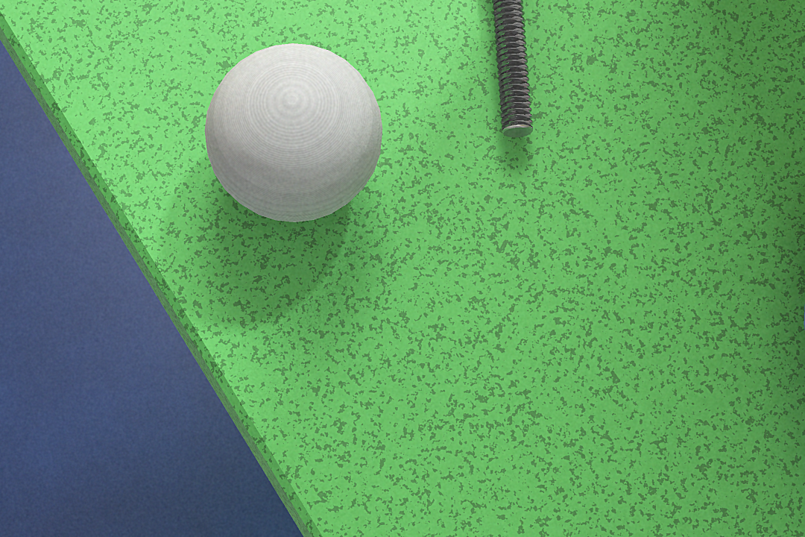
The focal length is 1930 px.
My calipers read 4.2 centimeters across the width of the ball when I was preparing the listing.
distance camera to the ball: 44.5 centimeters
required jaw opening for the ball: 4.2 centimeters
